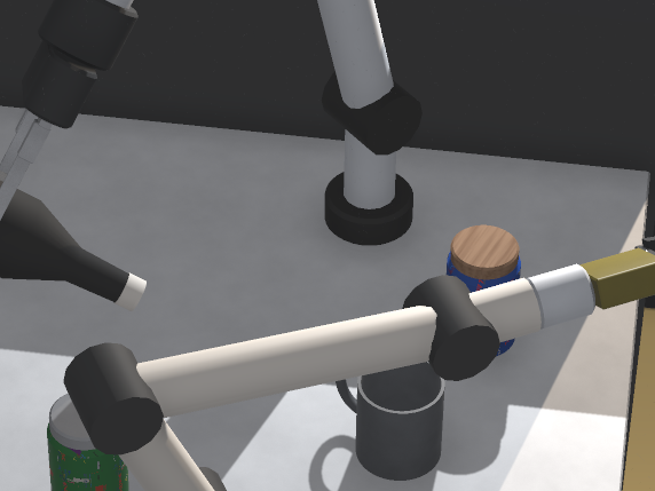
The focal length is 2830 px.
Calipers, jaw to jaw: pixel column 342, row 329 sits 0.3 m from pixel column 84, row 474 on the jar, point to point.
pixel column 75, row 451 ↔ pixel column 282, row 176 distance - 0.5 m
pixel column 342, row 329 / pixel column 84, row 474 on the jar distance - 0.3 m
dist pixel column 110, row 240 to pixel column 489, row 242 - 0.4 m
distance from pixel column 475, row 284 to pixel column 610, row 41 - 0.3 m
